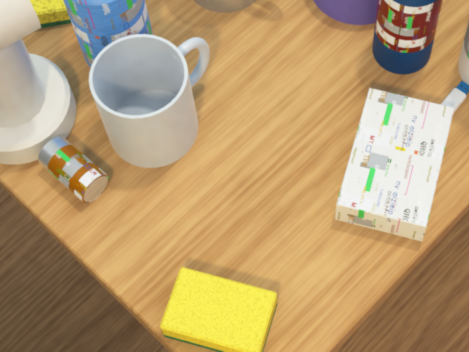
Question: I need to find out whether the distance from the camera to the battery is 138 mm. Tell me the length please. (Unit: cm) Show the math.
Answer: Distance from the camera ≈ 89.4 cm
Endpoints: (45, 145), (101, 193)
Apparent size = √((101 - 45)² + (193 - 145)²) = 74 px
Focal length ≈ 960 px
Actual size = distance from the camera × apparent size / focal length = 89.4 × 74 / 960 = 6.9 cm
